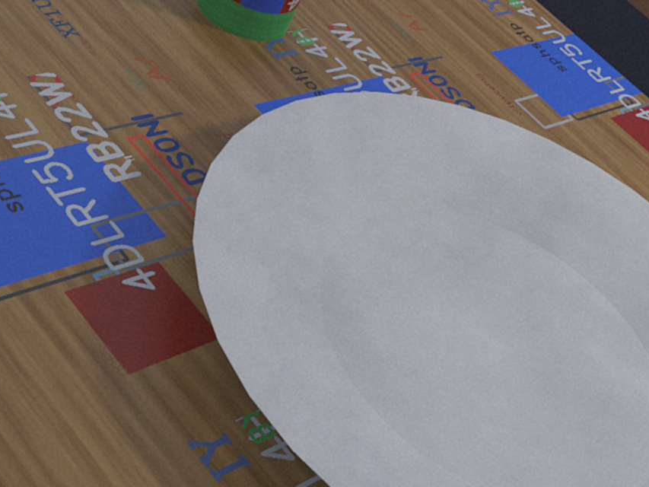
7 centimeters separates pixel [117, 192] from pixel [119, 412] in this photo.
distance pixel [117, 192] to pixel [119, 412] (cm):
7
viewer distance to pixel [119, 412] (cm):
26
